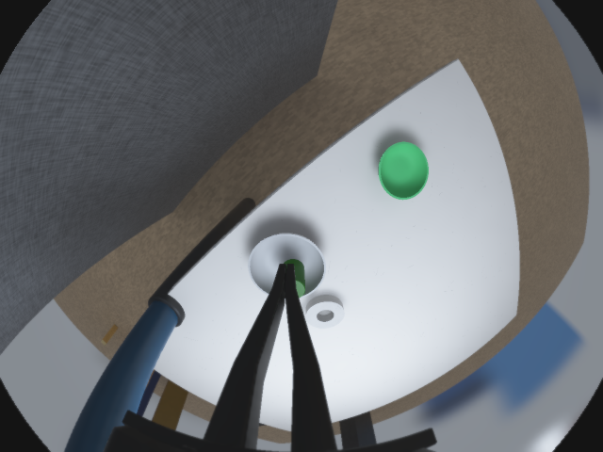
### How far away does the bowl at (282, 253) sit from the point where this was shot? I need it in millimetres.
roughly 323 mm

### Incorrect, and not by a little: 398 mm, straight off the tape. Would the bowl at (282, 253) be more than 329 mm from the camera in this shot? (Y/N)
Y

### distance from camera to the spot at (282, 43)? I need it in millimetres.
roughly 505 mm

